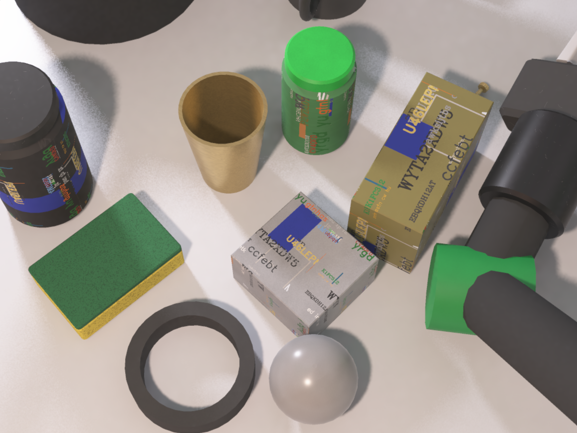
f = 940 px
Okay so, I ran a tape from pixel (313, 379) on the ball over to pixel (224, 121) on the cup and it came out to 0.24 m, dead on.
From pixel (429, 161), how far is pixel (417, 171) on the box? Around 0.013 m
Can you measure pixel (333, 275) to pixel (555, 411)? Around 0.198 m
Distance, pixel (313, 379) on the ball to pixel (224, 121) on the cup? 0.24 m
